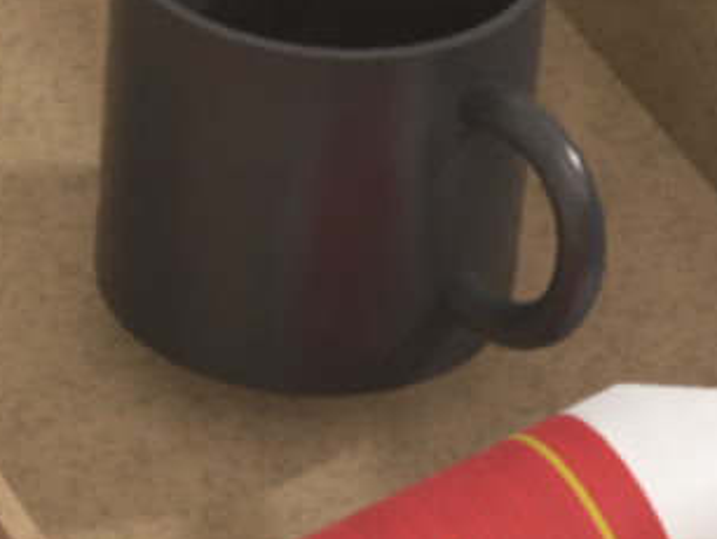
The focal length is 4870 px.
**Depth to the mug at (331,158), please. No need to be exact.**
38 in

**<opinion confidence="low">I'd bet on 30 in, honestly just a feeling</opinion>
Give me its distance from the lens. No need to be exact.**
38 in

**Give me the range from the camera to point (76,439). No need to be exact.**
40 in

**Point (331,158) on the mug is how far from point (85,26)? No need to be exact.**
6 in

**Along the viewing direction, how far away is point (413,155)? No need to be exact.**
38 in

